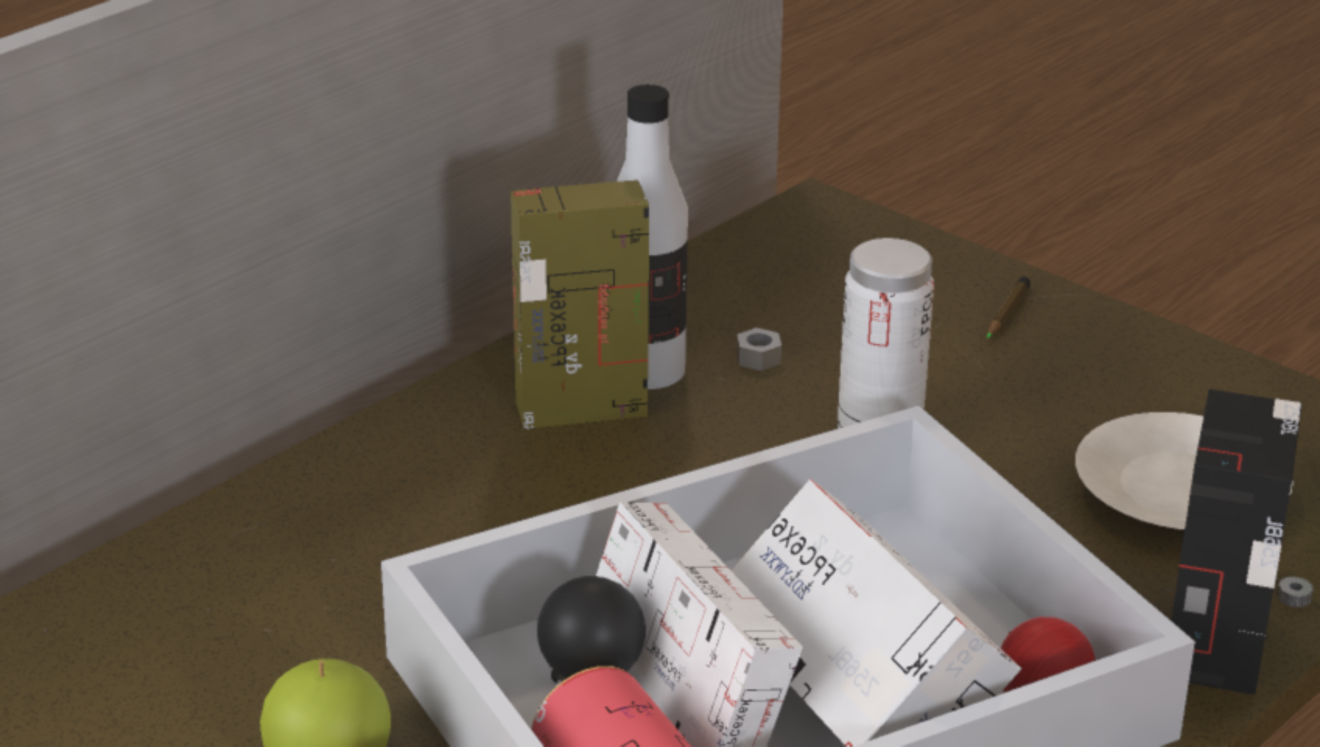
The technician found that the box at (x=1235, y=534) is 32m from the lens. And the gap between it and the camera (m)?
Roughly 1.49m. The 32m figure must have the wrong number or unit.
